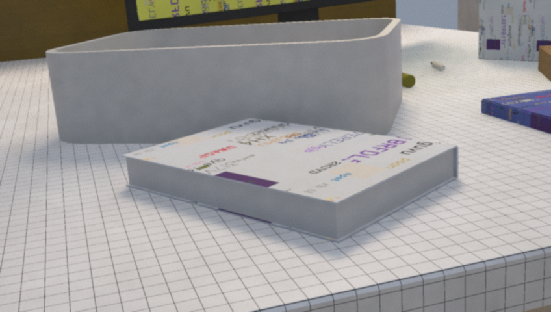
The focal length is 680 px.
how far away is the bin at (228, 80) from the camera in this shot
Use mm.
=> 511 millimetres
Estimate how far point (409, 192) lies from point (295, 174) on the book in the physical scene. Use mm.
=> 63 millimetres
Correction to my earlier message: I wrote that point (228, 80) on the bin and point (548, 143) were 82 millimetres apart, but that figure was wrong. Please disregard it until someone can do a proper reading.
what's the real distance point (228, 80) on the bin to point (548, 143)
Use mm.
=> 232 millimetres
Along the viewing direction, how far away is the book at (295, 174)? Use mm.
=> 364 millimetres
